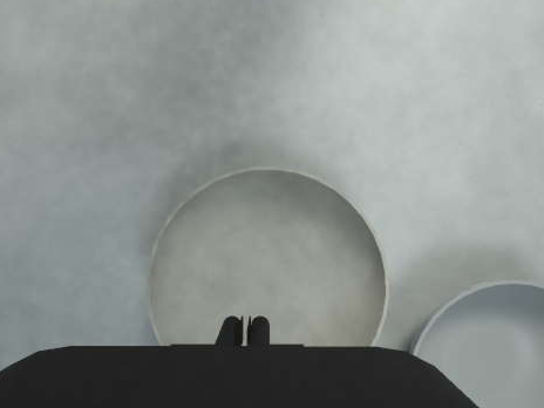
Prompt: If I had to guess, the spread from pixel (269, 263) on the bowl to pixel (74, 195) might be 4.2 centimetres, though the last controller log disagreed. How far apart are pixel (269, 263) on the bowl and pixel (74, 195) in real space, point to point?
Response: about 19.8 centimetres

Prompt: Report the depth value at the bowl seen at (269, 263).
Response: about 31.1 centimetres

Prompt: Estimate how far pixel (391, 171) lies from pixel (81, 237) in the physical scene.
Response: about 30.4 centimetres

